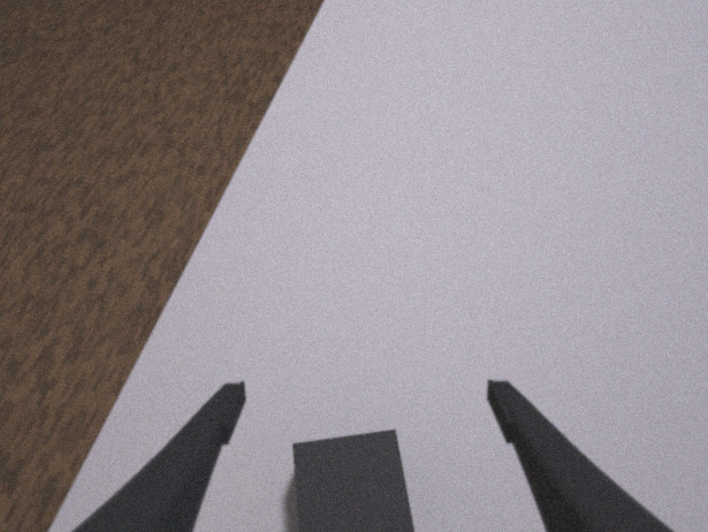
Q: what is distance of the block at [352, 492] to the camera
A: 0.271 meters
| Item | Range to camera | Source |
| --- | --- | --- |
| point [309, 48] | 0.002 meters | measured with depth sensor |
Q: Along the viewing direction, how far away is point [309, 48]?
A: That 0.002 meters doesn't fit this picture. I'd estimate 0.551 meters.
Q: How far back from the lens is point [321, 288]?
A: 0.39 meters
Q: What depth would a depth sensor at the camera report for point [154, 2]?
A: 1.703 meters
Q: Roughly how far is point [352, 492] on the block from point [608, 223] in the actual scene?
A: 0.313 meters
